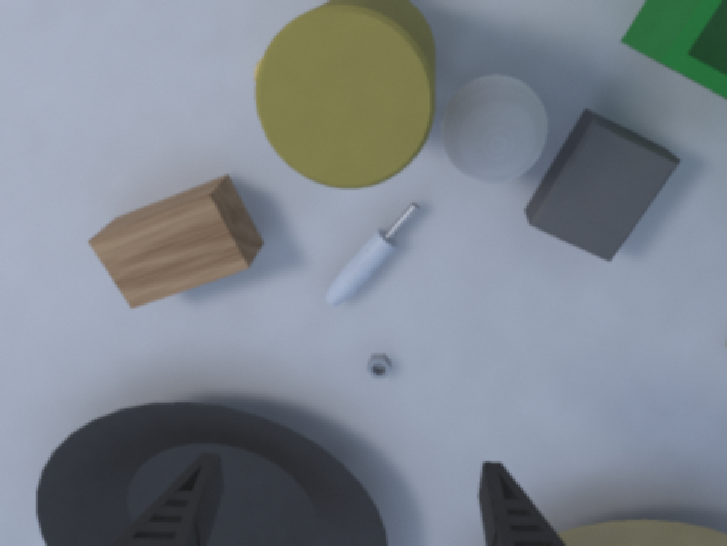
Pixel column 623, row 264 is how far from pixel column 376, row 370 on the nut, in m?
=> Roughly 0.114 m.
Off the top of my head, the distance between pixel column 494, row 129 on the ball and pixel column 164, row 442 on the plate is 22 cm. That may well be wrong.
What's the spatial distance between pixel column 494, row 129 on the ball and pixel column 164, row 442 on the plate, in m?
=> Roughly 0.217 m.
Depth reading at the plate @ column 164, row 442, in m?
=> Roughly 0.311 m.
